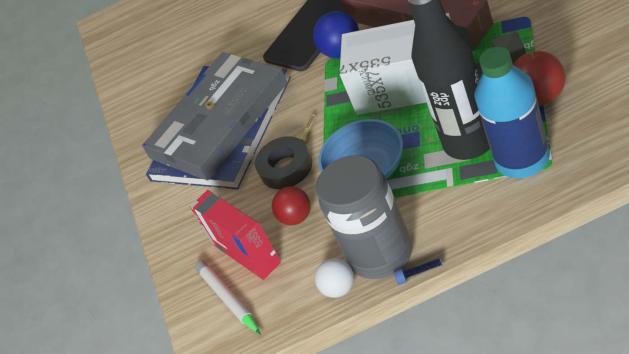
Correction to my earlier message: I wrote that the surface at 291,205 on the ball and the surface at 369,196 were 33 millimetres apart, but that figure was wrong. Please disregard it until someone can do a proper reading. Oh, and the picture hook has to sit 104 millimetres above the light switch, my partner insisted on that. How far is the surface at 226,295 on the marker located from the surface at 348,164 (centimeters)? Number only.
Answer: 20.6
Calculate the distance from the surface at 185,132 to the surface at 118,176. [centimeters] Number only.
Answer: 138.4
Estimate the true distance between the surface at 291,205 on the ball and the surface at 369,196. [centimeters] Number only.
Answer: 16
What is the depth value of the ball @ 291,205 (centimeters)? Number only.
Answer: 123.4
